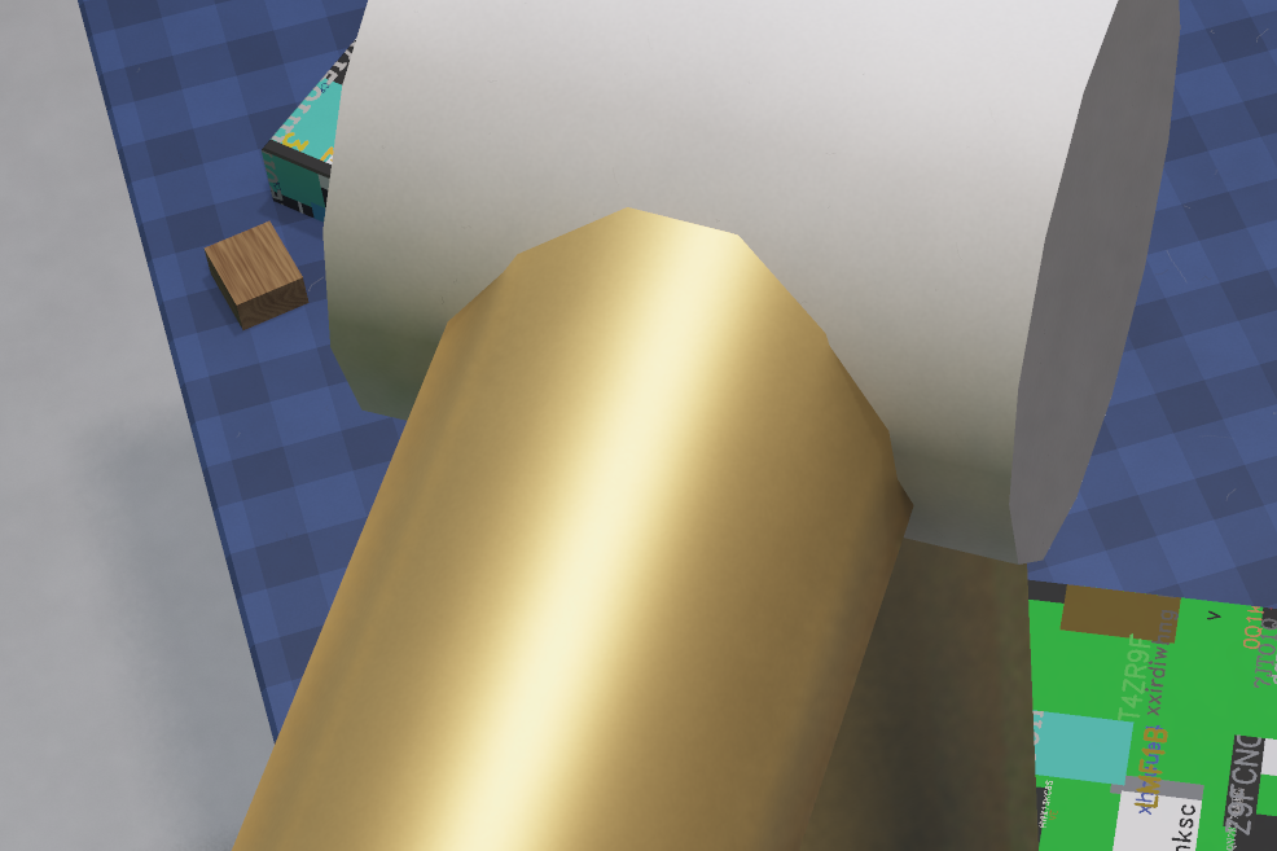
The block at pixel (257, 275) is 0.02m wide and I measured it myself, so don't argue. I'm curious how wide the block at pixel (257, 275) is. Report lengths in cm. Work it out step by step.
Actual size = 2.0 cm (as stated)
No estimate is needed, so the answer is 2.0 cm.
